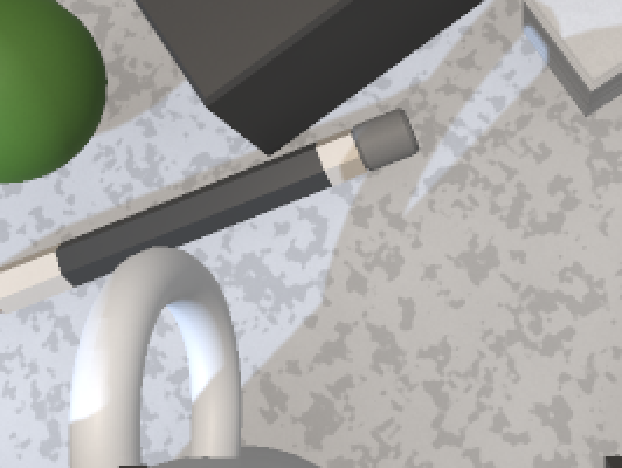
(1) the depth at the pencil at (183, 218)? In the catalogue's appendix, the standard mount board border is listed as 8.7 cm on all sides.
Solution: The depth is 21.3 cm.
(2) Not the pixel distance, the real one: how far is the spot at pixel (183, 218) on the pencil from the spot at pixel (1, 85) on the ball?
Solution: It's about 4.7 cm.
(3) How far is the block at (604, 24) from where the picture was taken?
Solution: It's 18.5 cm away.
